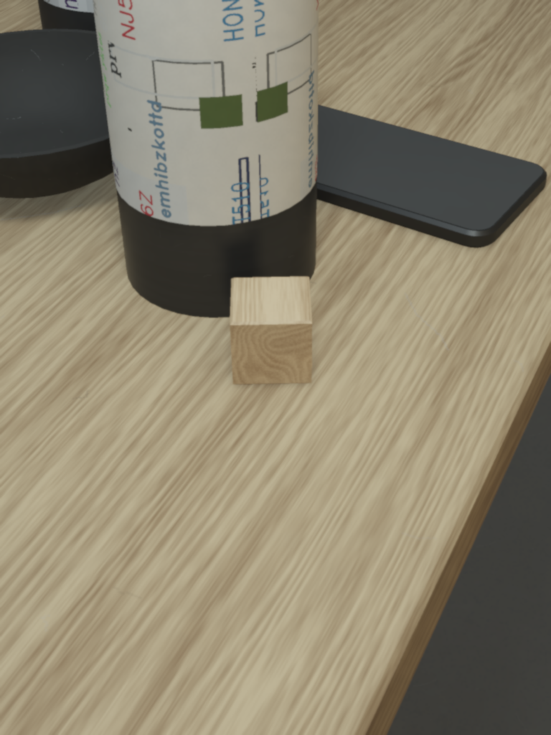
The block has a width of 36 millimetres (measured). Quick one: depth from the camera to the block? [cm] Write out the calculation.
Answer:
True size = 3.6 cm (as stated)
Edge pixels: (230, 331), (311, 329)
Size in the image = √((311 - 230)² + (331 - 329)²) = 81 px
Focal length ≈ 1060 px
Distance = focal length · true size / size in the image = 1060 · 3.6 / 81 = 47.1 cm
